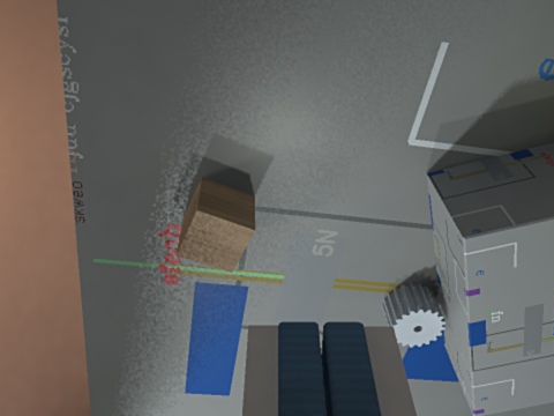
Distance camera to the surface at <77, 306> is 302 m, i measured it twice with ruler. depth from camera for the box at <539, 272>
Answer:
roughly 227mm
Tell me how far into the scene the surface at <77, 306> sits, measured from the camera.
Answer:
That 302 m doesn't fit this picture. I'd estimate 302mm.
